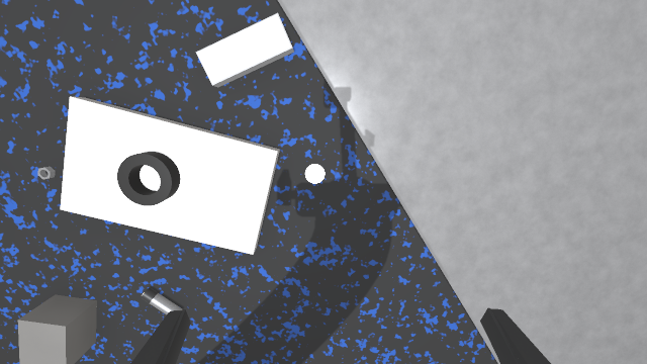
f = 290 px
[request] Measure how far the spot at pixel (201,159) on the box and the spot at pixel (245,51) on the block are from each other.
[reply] I'd say 12.1 centimetres.
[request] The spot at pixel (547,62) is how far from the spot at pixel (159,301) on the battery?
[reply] Straight line: 125 centimetres.
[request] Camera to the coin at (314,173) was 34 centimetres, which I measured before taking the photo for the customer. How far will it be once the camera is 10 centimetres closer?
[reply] That comes to 24 centimetres.
